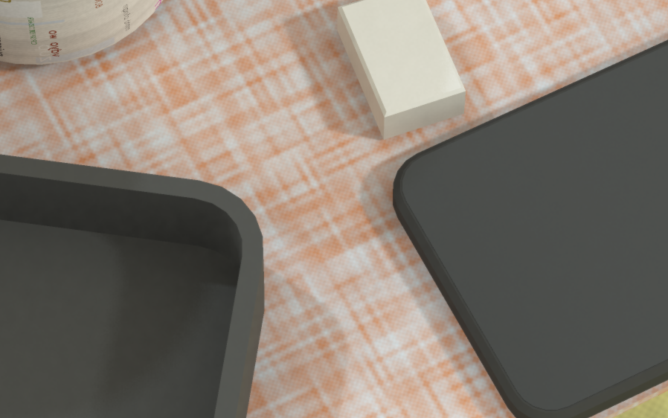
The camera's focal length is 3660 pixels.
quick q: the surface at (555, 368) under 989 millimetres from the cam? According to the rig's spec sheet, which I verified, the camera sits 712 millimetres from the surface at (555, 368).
yes

